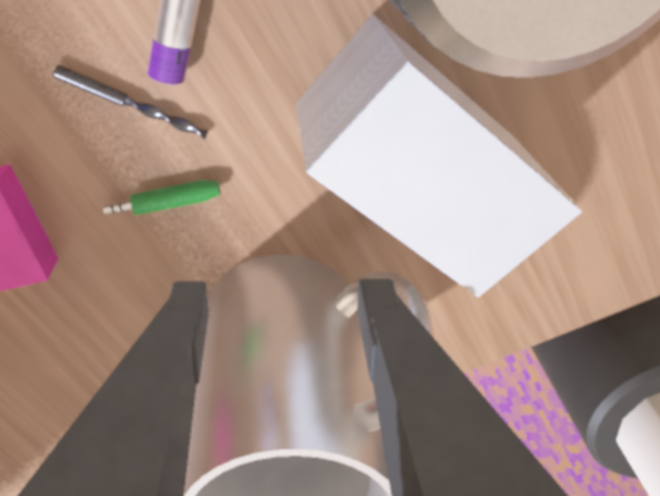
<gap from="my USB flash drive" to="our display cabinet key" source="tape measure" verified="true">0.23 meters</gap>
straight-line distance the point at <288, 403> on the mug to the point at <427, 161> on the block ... 0.09 meters
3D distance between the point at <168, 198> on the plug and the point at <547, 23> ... 0.18 meters
